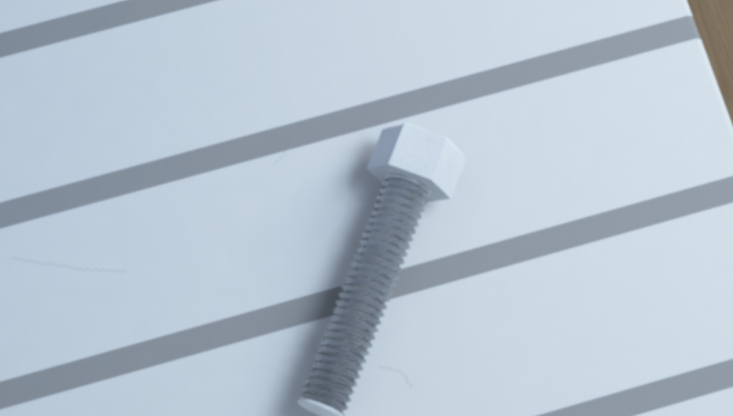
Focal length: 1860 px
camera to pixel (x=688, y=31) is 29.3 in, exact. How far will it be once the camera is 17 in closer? Going by the figure you gave, it's 12.3 in.
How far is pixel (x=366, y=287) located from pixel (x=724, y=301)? I get 5.5 in.
